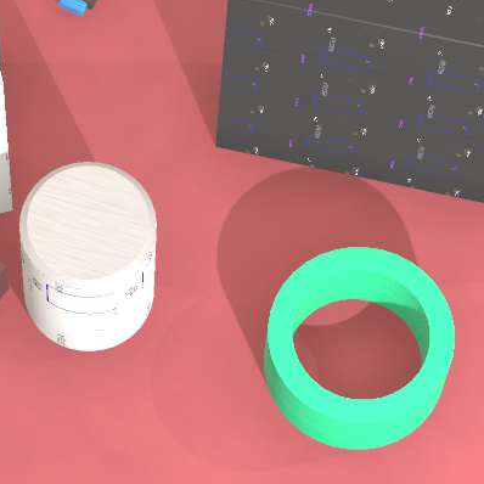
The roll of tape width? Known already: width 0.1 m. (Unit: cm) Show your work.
Physical size ≈ 10.0 cm, as given
There's nothing to calculate: the width is 10.0 cm.
